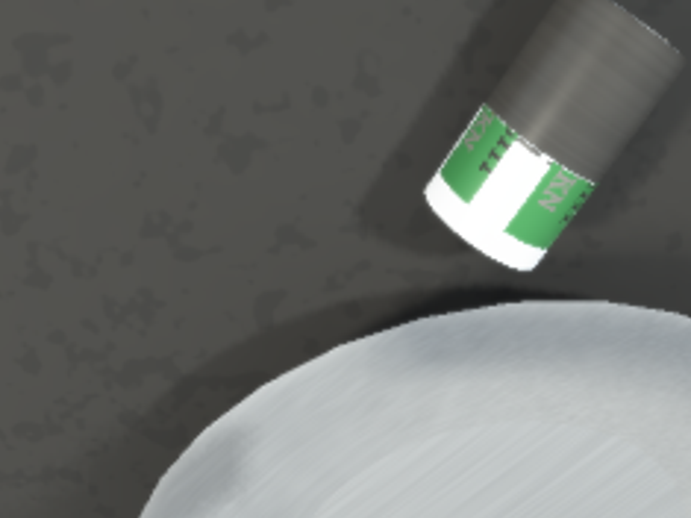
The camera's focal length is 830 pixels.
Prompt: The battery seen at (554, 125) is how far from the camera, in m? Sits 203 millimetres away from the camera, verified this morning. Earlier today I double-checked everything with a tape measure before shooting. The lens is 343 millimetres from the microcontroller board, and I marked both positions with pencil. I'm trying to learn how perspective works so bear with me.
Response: 0.203 m.

